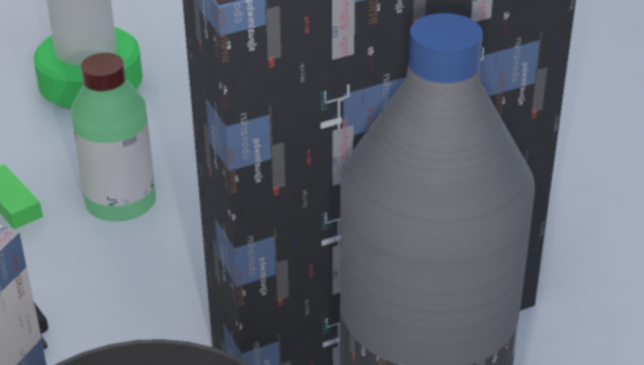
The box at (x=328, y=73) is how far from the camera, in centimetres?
The camera depth at the box at (x=328, y=73) is 63.3 cm.

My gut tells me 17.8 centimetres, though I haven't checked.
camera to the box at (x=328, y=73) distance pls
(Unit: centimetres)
The box at (x=328, y=73) has a depth from the camera of 63.3 cm.

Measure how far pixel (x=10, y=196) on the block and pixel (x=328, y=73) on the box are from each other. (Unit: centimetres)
A string stretched from pixel (x=10, y=196) on the block to pixel (x=328, y=73) on the box would measure 36.2 cm.

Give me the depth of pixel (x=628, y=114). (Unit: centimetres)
The camera is separated from pixel (x=628, y=114) by 100.3 cm.

